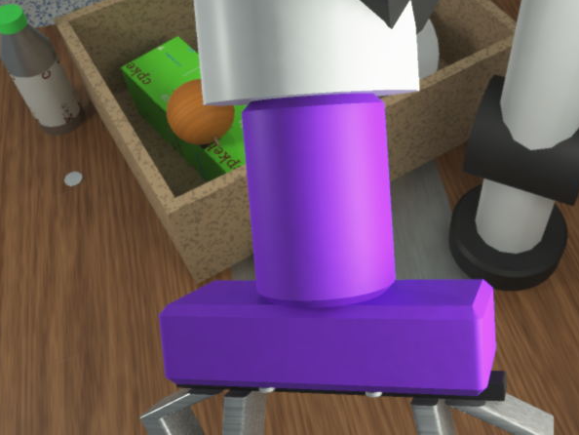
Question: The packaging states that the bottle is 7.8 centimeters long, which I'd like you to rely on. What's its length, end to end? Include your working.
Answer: Physical size = 7.8 cm (as stated)
No estimate is needed, so the answer is 7.8 cm.
